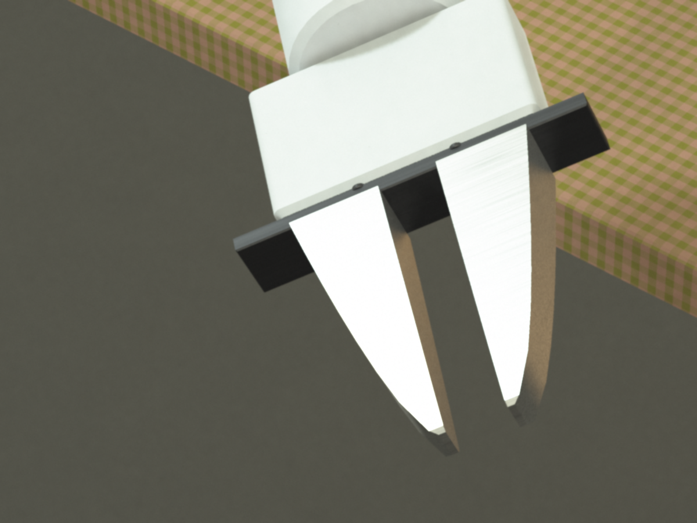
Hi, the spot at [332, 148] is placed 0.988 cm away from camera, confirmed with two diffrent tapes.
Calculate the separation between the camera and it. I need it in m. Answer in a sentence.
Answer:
I think there's been a mix-up: it looks like 0.988 m, not 0.988 cm.
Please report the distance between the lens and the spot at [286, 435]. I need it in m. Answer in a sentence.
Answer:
The depth is 2.129 m.
